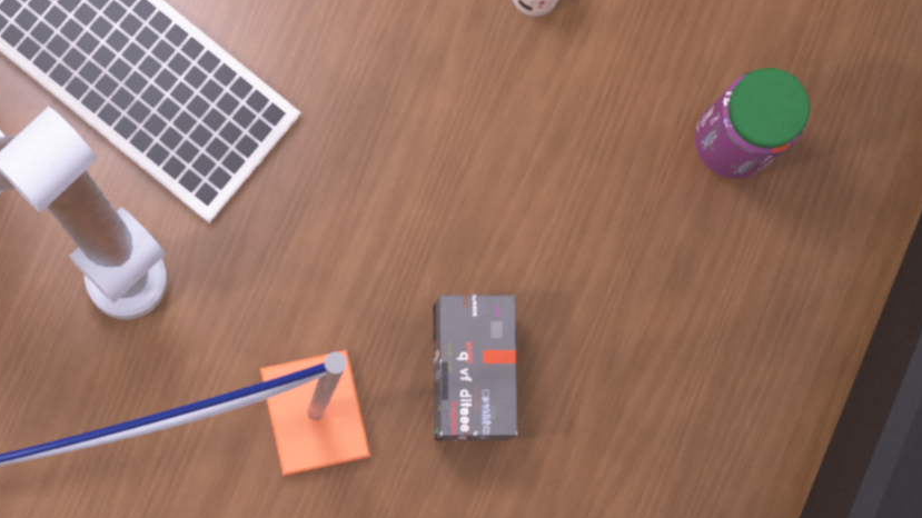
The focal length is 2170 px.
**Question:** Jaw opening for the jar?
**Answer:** Roughly 0.07 metres

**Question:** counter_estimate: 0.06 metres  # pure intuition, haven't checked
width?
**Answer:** Roughly 0.07 metres

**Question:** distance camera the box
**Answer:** Roughly 1.88 metres

